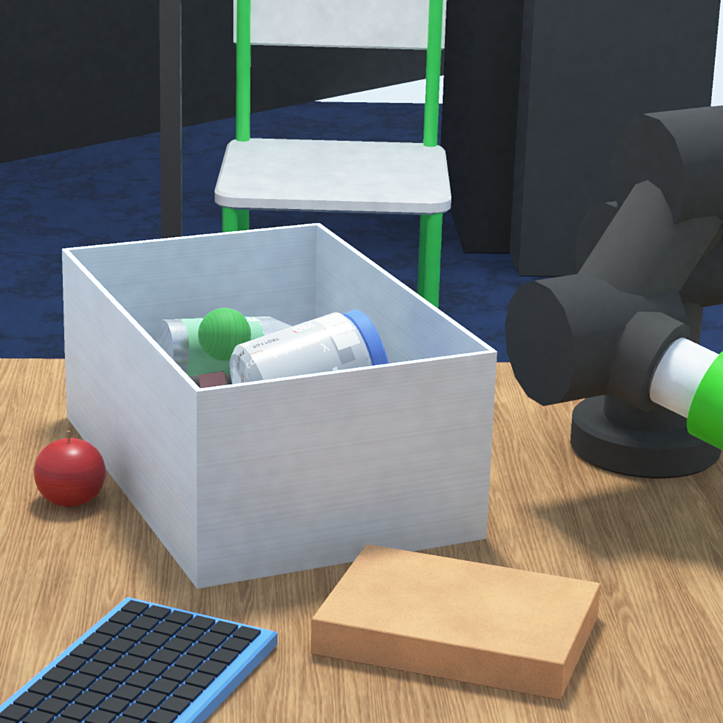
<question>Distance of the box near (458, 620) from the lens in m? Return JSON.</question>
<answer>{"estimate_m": 1.47}</answer>
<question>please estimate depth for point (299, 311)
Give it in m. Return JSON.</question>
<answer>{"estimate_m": 1.96}</answer>
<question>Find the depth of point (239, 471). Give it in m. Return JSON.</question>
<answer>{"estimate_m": 1.55}</answer>
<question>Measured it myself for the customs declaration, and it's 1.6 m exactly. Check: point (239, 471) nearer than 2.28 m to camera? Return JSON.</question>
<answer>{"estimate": true}</answer>
